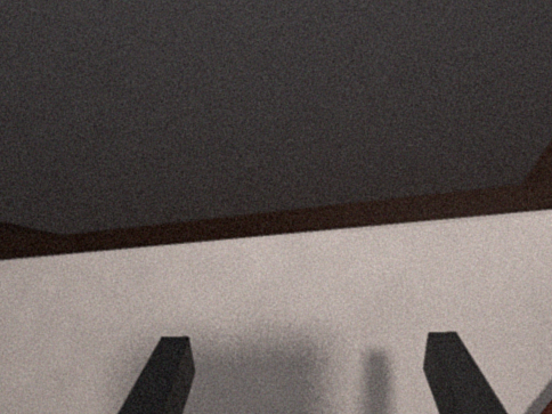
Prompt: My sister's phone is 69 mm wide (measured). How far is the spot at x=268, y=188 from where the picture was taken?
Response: About 998 mm.

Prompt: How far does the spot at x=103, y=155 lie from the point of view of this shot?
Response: About 798 mm.

